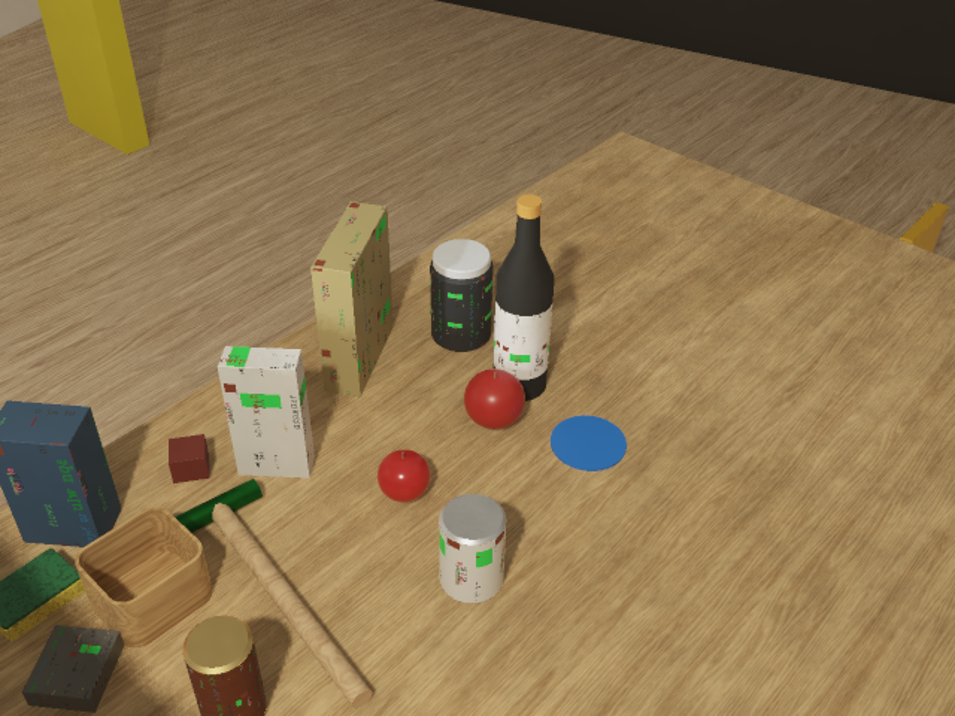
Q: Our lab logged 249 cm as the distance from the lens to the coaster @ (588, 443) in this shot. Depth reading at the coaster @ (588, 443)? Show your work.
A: Distance from the camera ≈ 249.0 cm, as given
No estimate is needed, so the answer is 249.0 cm.
